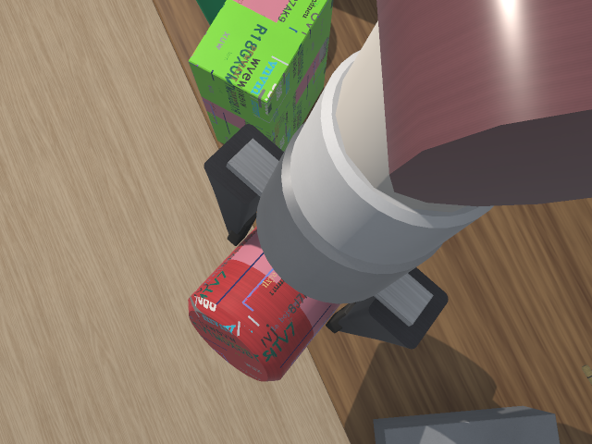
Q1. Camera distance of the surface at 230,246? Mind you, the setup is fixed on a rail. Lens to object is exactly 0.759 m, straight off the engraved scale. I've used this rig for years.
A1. The depth is 0.759 m.

